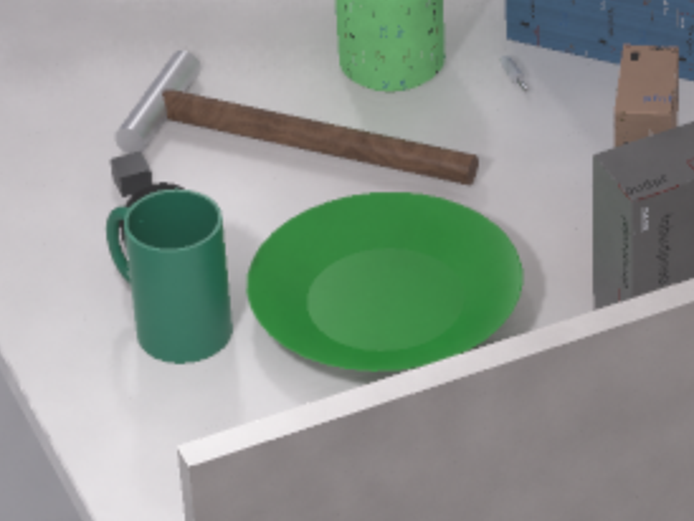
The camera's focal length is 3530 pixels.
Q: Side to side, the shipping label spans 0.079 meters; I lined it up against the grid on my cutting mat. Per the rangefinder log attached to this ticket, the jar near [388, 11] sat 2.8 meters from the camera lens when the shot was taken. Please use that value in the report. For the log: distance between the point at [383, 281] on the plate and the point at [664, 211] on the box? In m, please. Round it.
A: 0.3 meters
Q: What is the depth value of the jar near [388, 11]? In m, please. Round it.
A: 2.8 meters
